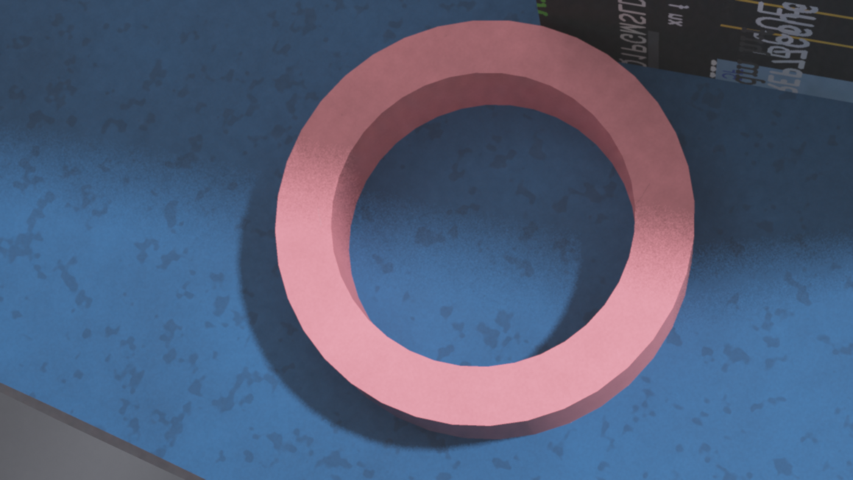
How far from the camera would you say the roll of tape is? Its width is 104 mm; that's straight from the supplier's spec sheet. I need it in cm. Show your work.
True span ≈ 10.4 cm (your figure)
Edges: (275, 226), (693, 233)
Span in the image = sqrt((693 - 275)^2 + (233 - 226)^2) = 418 px
Focal length ≈ 1570 px
Distance = focal length * true span / span in the image = 1570 * 10.4 / 418 = 39.1 cm
